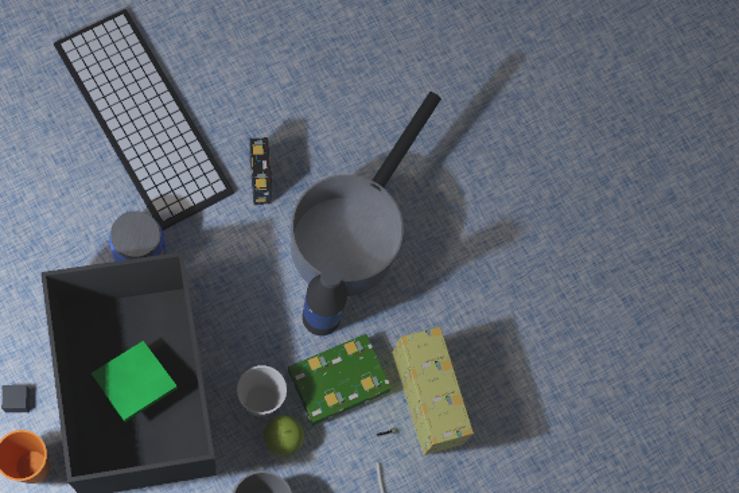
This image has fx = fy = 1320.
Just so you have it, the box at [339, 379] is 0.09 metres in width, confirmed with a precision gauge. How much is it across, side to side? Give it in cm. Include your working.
True size ≈ 9.0 cm (from the question)
So the width is 9.0 cm.
